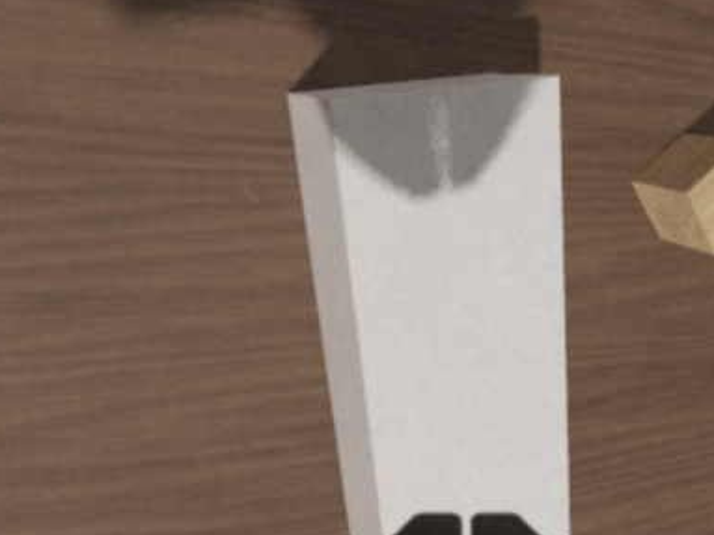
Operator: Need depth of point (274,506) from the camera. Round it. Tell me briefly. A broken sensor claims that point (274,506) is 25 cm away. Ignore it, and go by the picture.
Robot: Around 21 cm.
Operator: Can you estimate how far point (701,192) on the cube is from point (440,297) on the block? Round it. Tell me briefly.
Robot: Somewhere around 10 cm.
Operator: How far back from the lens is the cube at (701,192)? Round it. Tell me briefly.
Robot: It's 20 cm away.
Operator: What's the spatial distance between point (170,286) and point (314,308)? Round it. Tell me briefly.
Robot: That's roughly 4 cm.
